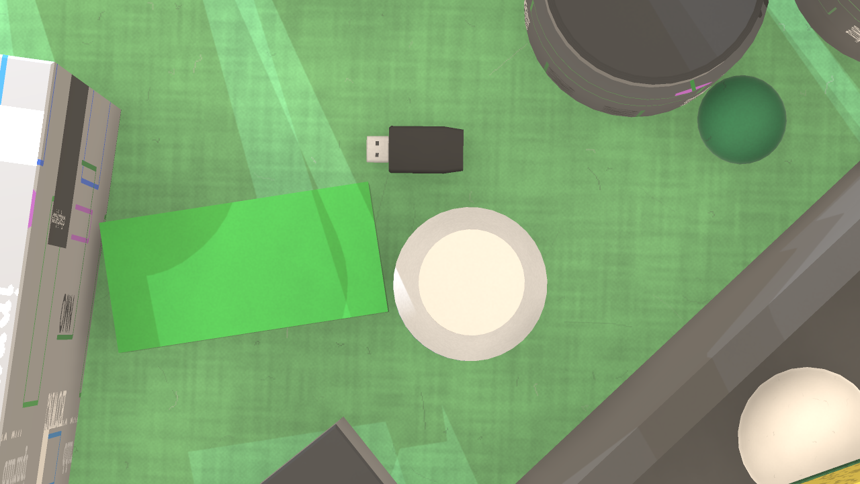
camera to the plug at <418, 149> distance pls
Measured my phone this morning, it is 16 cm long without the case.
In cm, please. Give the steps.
Actual span ≈ 1.5 cm
Endpoints: (414, 126), (414, 173)
Apparent span = 173 - 126 = 47 px
Focal length ≈ 3460 px
Depth = focal length × actual span / apparent span = 3460 × 1.5 / 47 = 110.4 cm
